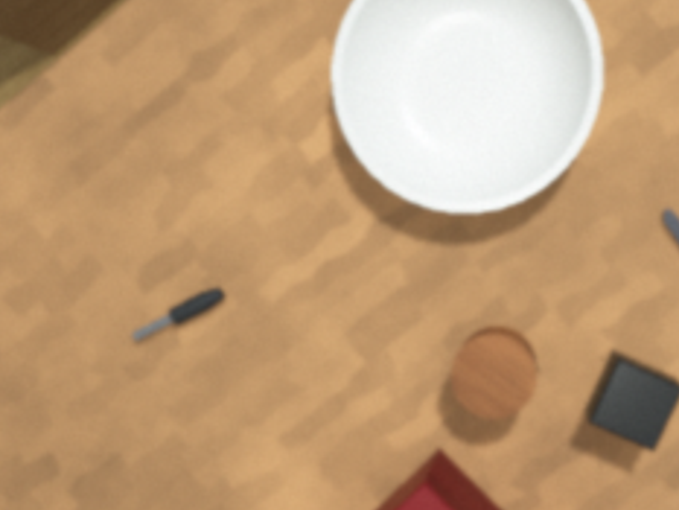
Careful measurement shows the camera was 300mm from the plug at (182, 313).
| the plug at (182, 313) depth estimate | 300mm |
